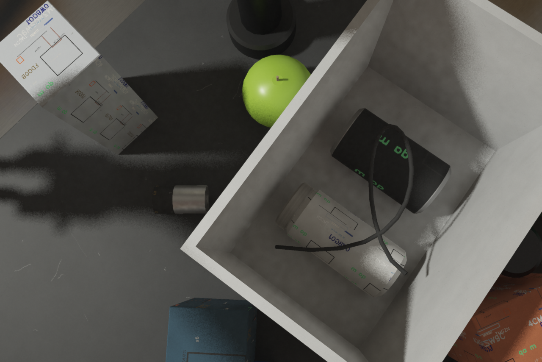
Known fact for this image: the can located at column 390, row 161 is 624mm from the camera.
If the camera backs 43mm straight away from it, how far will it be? 667mm
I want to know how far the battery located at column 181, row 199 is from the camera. Roughly 668mm
